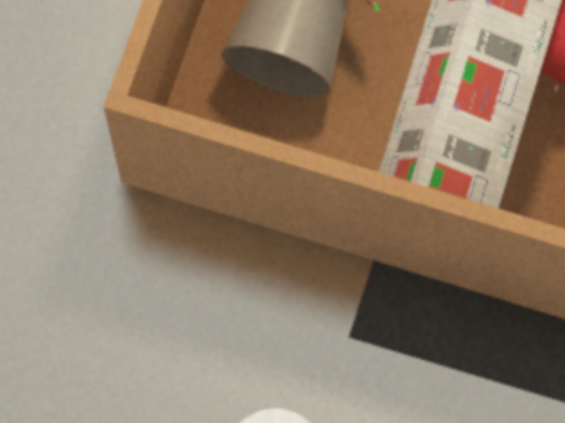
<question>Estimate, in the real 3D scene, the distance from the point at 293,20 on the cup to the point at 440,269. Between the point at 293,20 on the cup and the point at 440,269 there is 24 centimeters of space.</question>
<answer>24 centimeters</answer>
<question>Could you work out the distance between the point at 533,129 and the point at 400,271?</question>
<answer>17 centimeters</answer>
